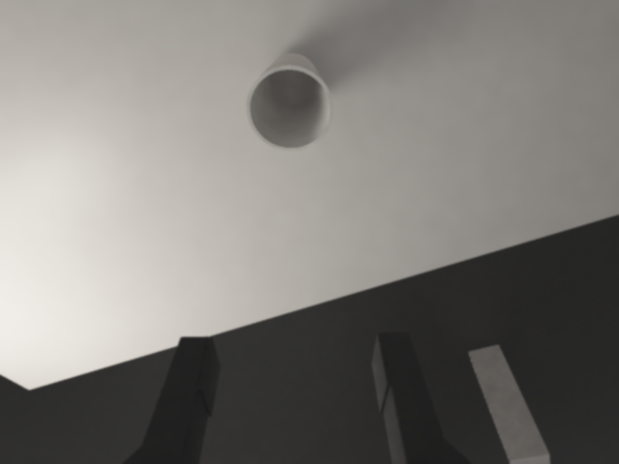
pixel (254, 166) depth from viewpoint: 43 cm.
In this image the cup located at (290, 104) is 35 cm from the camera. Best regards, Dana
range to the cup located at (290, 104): 35 cm.
